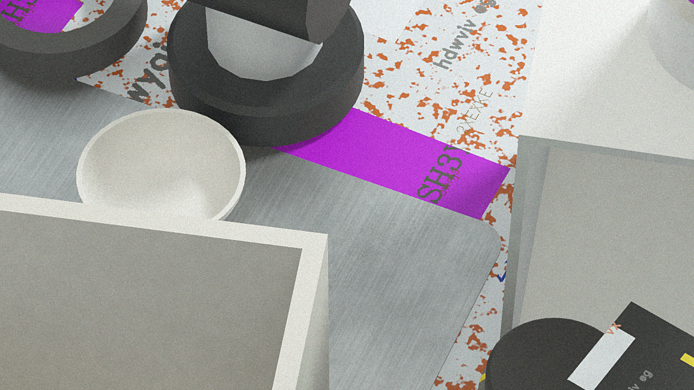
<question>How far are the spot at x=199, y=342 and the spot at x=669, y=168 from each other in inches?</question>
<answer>Looks like 12.7 inches.</answer>
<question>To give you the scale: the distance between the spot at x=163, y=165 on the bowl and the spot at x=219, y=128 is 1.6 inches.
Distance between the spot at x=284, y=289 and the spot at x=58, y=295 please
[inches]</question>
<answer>Straight line: 4.5 inches.</answer>
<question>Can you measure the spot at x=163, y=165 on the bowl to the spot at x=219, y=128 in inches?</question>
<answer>It comes to 1.6 inches.</answer>
